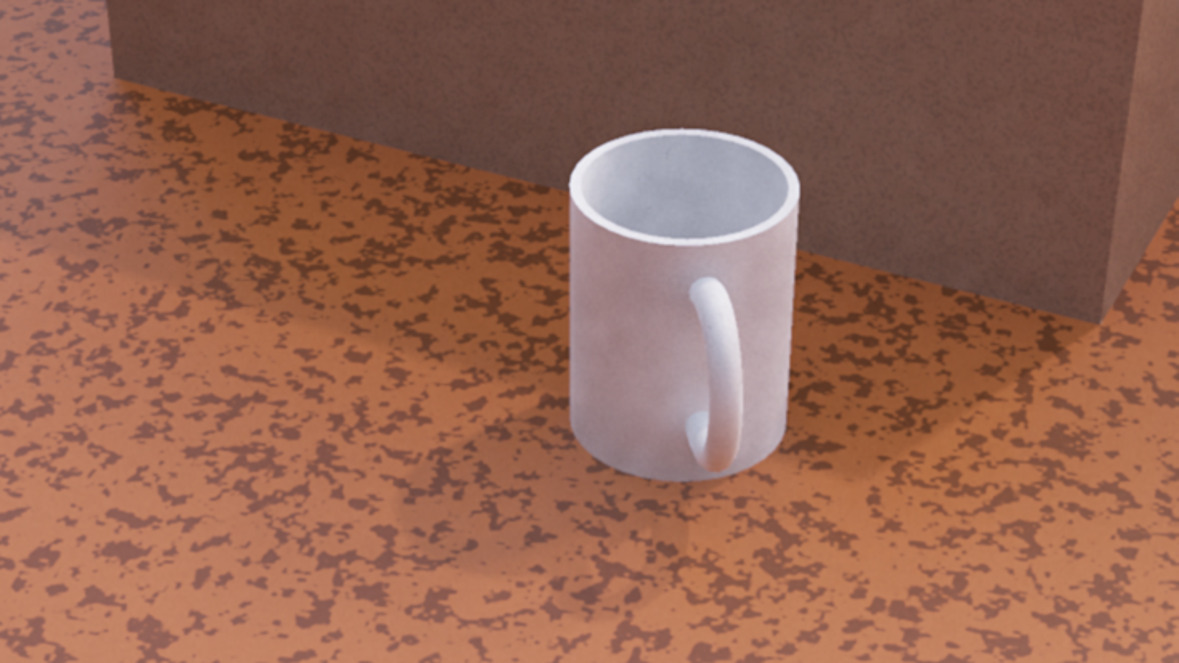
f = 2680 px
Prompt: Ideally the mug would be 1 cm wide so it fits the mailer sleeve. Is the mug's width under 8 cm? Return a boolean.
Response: true

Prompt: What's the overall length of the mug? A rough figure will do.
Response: 11 cm

